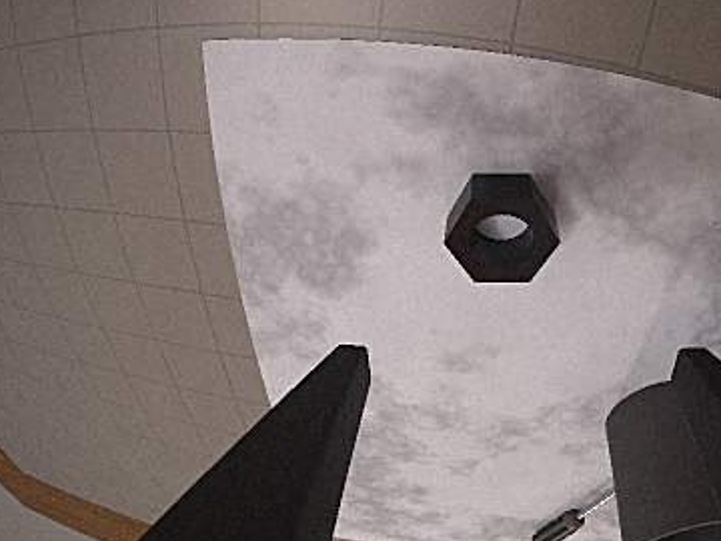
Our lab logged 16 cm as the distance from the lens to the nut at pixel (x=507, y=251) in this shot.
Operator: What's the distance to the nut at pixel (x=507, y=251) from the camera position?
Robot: 16 cm
